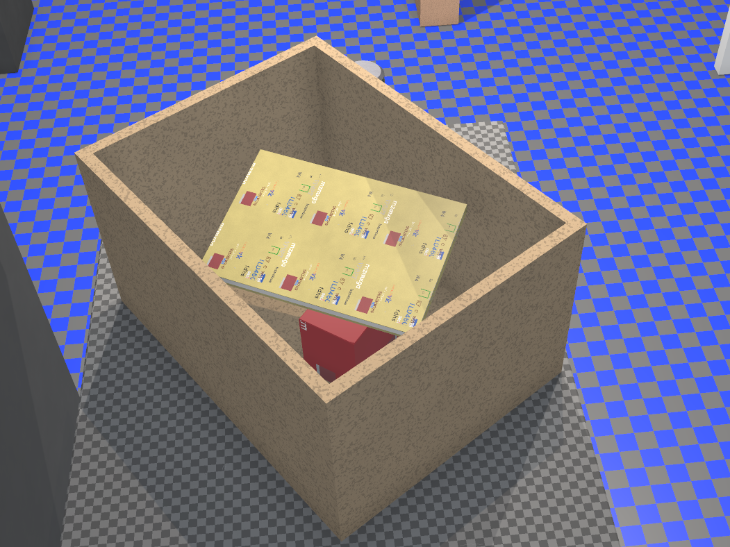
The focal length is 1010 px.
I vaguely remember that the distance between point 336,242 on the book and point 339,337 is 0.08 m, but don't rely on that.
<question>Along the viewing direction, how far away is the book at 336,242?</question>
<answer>roughly 0.985 m</answer>
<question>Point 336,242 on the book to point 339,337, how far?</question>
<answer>roughly 0.094 m</answer>
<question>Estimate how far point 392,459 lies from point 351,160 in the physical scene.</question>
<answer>roughly 0.399 m</answer>
